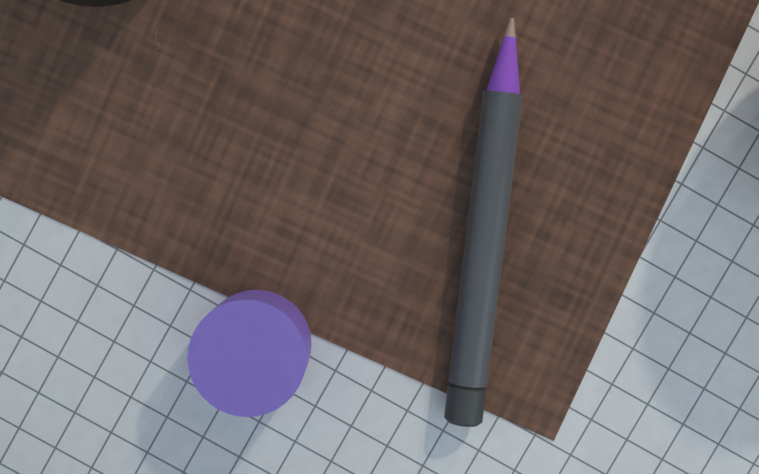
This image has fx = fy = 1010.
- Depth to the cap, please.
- 26.2cm
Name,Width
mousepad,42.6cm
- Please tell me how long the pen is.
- 11.1cm
